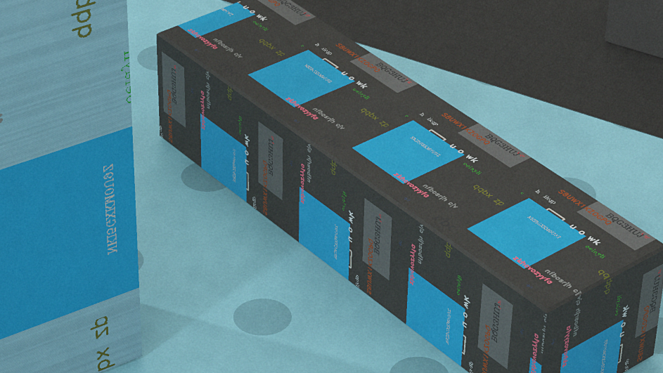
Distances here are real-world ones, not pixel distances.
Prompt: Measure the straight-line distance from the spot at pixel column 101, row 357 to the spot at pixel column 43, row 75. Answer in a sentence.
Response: I get 9.8 centimeters.

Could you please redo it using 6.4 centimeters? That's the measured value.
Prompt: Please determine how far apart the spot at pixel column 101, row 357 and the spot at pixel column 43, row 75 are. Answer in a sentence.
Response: The answer is 6.4 centimeters.

